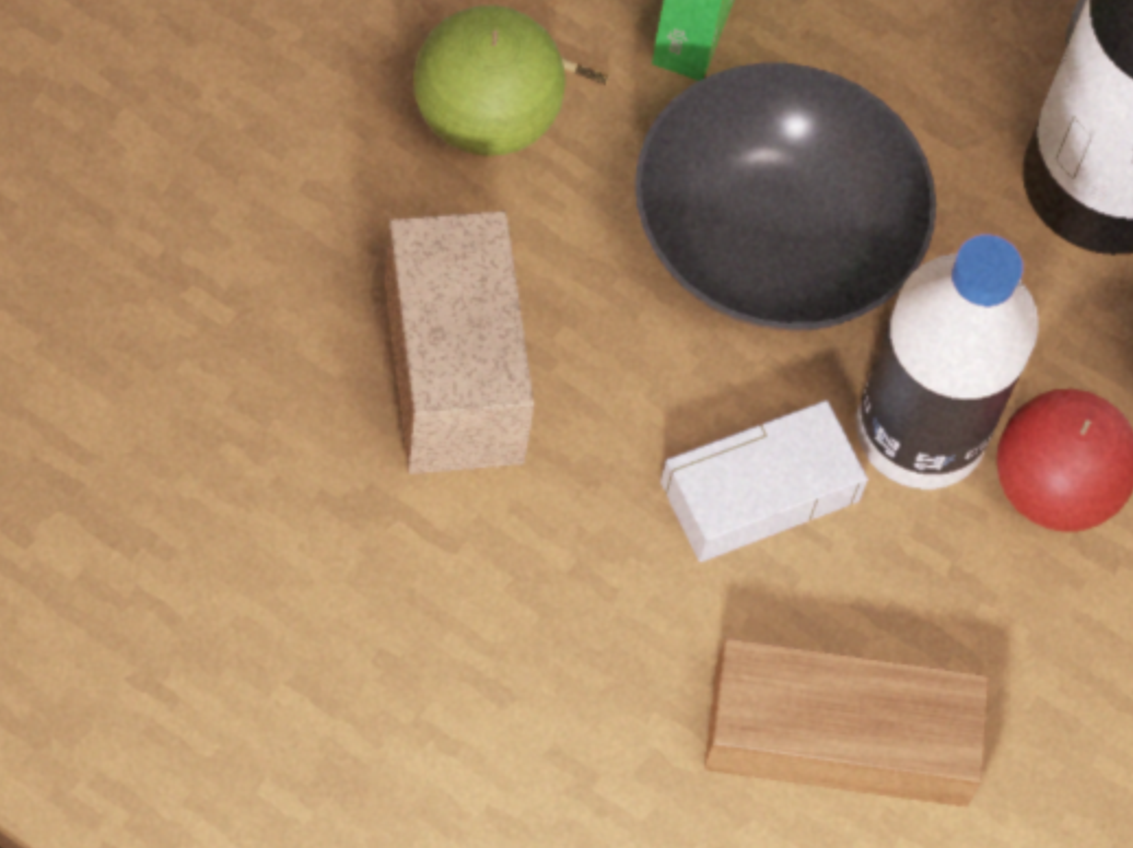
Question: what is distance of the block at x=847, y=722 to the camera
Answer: Maybe 1.54 m.

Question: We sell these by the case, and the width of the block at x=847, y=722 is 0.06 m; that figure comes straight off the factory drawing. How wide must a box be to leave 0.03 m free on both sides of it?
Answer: It works out to 0.12 m.

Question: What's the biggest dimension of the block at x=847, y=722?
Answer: It's 0.13 m long.

